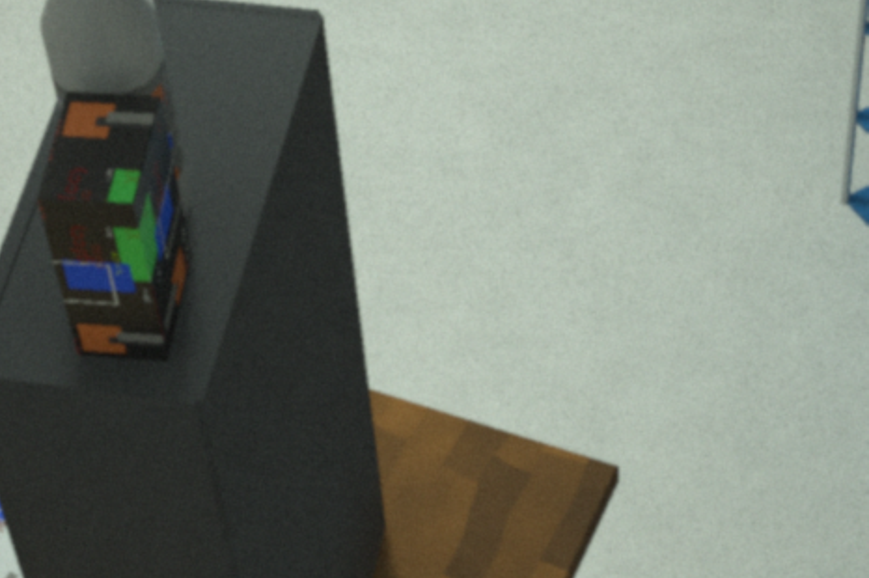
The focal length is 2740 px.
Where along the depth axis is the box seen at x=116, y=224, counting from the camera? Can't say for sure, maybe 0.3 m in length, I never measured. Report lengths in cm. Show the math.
Actual size ≈ 18.7 cm
Endpoints: (88, 94), (140, 359)
Apparent size = √((140 - 88)² + (359 - 94)²) = 270 px
Depth = focal length × actual size / apparent size = 2740 × 18.7 / 270 = 189.8 cm
